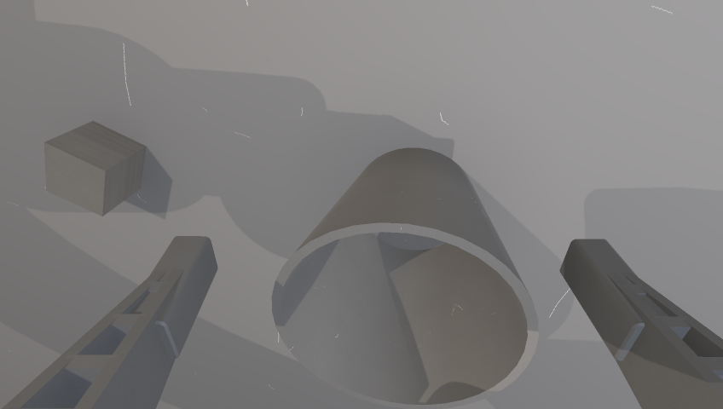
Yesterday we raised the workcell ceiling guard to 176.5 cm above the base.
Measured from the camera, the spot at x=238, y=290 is 24.4 cm away.
